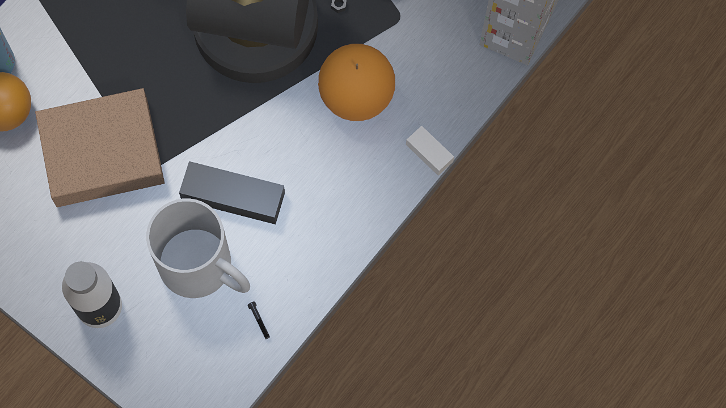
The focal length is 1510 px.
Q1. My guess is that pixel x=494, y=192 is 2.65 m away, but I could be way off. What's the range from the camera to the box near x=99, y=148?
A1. The box near x=99, y=148 is at a depth of 1.61 m.

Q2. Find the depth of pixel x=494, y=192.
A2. Pixel x=494, y=192 sits 2.59 m from the camera.

